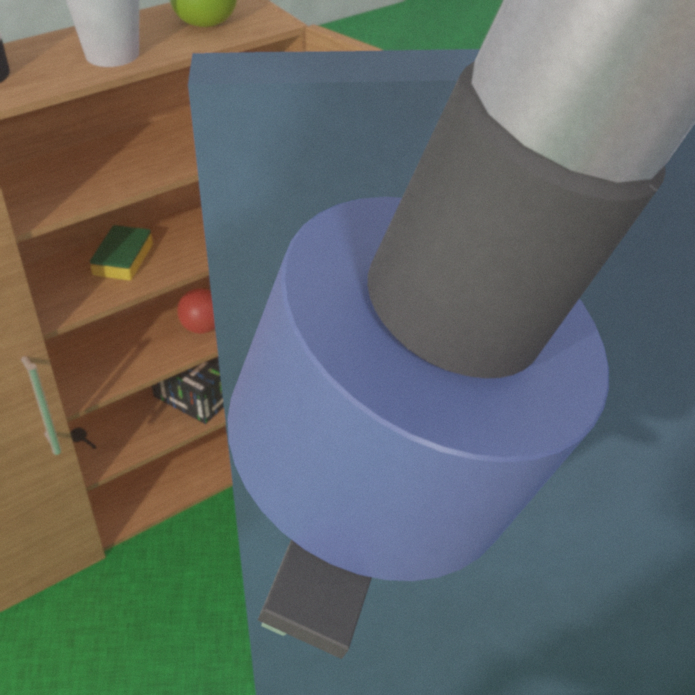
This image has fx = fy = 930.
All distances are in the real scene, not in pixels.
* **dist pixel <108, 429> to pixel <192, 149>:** 49.8 centimeters.
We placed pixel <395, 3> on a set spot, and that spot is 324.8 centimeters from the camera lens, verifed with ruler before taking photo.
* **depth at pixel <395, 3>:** 324.8 centimeters.
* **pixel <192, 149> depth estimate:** 127.5 centimeters.
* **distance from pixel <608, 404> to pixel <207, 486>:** 134.5 centimeters.
